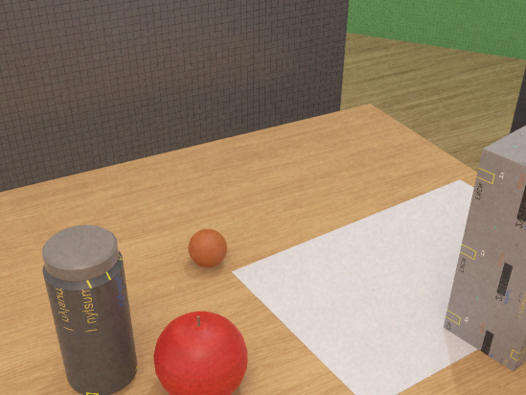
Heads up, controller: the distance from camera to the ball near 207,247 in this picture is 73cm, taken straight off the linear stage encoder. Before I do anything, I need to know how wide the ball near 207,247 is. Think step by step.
Depth: about 73.0 cm (given)
Edges: (189, 248), (226, 248)
Size in pixels = 226 - 189 = 37 px
Focal length: about 680 px
Actual size = depth * size in pixels / focal length = 73.0 * 37 / 680 = 4.0 cm
